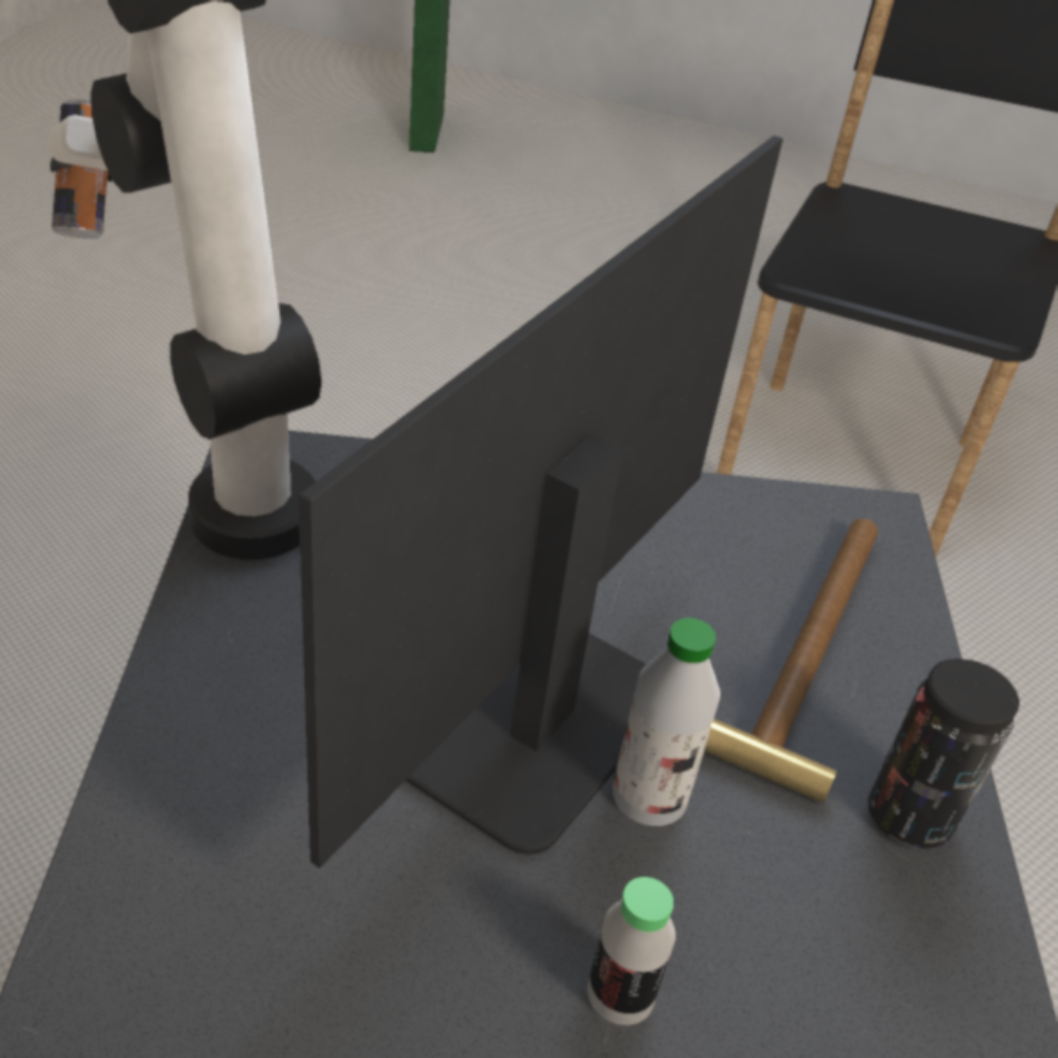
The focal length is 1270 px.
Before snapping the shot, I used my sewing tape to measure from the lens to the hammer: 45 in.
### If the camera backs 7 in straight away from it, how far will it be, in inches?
Going by the figure you gave, it's 52 in.

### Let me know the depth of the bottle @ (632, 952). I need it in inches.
The camera is 34.4 in from the bottle @ (632, 952).

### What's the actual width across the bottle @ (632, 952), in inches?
1.8 in

